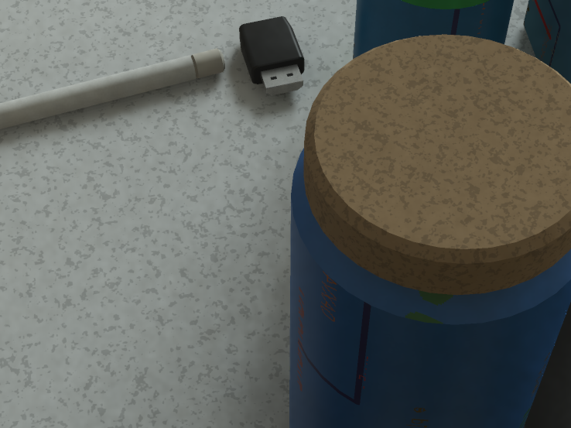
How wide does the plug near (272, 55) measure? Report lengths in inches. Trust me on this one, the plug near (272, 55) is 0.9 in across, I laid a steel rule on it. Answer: 0.9 in
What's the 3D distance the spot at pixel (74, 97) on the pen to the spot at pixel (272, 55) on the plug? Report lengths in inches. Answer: 3.2 in
